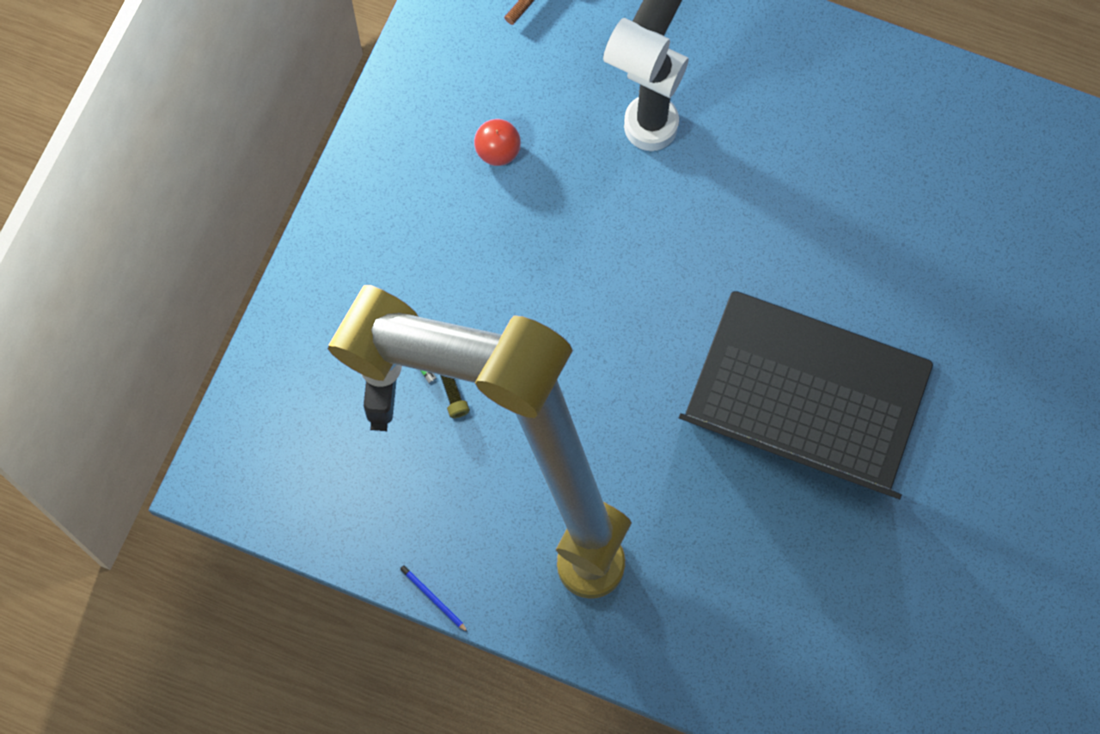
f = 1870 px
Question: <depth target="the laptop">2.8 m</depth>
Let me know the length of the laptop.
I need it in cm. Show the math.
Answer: Distance = 280.0 cm (your figure)
Endpoints: (708, 354), (911, 428)
Size in pixels = sqrt((911 - 708)^2 + (428 - 354)^2) = 216 px
True size = distance * size in pixels / focal length = 280.0 * 216 / 1870 = 32.3 cm
